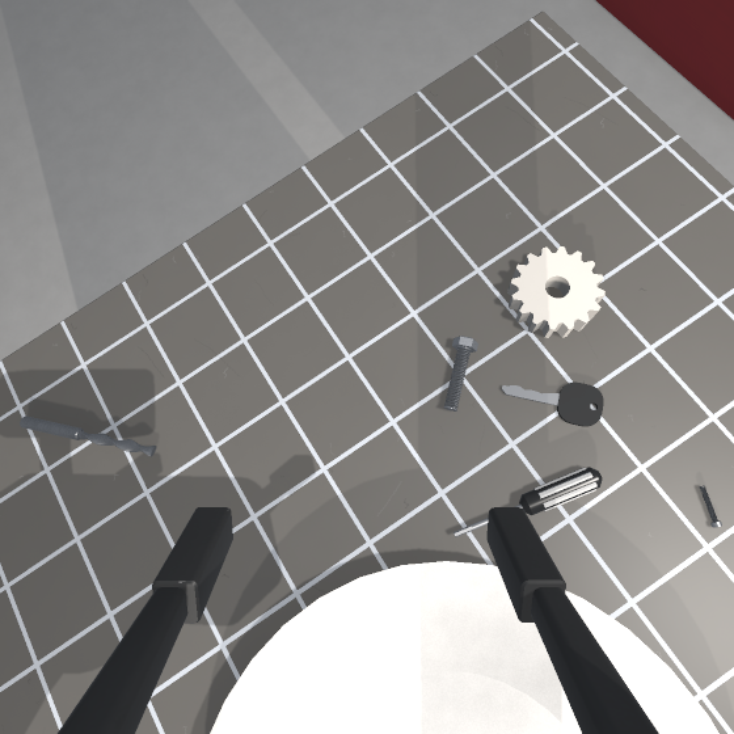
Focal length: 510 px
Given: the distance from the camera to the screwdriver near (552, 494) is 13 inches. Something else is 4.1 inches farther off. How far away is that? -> 17.1 inches.
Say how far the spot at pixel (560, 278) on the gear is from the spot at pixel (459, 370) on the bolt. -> 3.9 inches.
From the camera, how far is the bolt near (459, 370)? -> 14.2 inches.
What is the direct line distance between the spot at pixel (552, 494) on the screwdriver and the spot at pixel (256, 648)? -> 8.8 inches.
